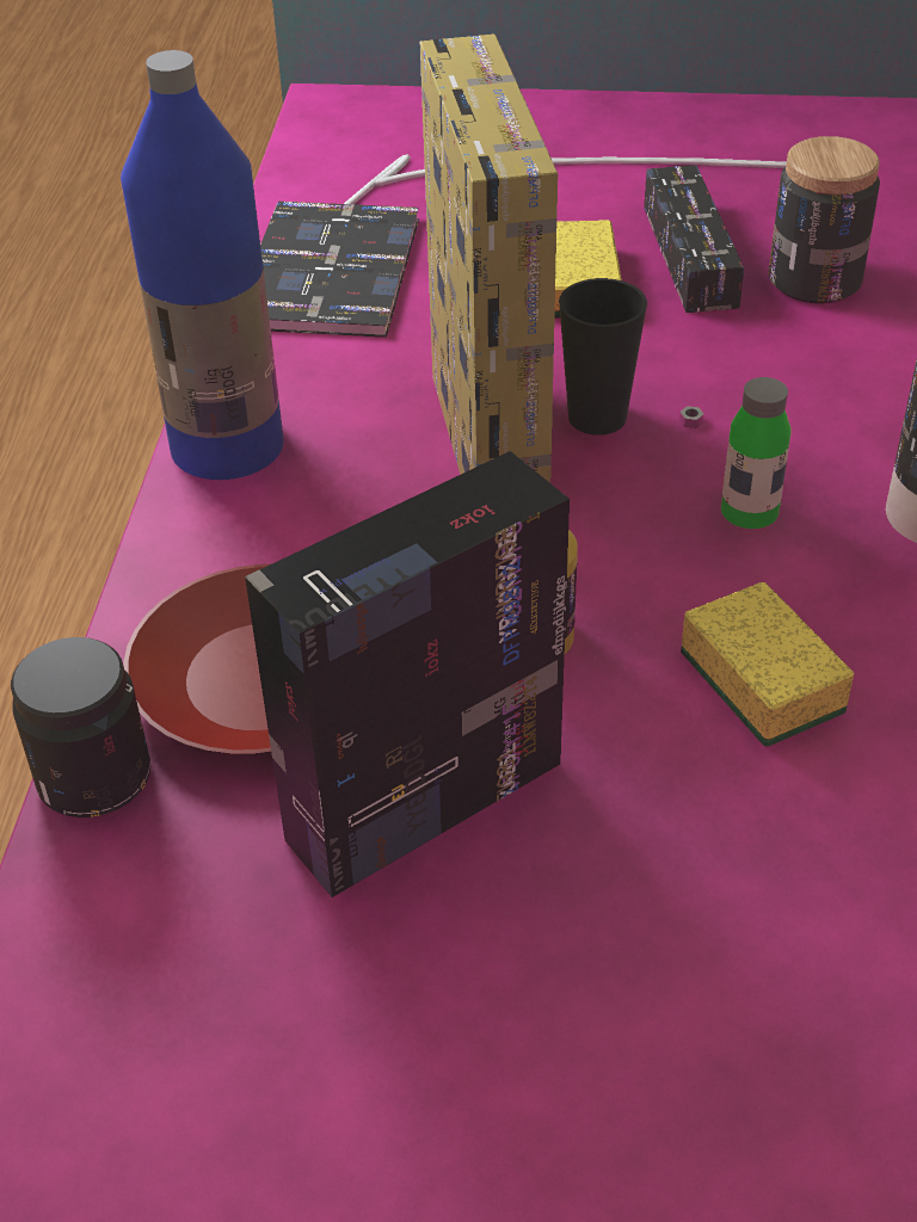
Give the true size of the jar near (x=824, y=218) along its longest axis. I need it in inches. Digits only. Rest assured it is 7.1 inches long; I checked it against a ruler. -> 7.1
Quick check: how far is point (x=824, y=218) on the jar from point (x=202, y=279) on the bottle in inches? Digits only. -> 27.7
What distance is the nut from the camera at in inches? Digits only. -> 66
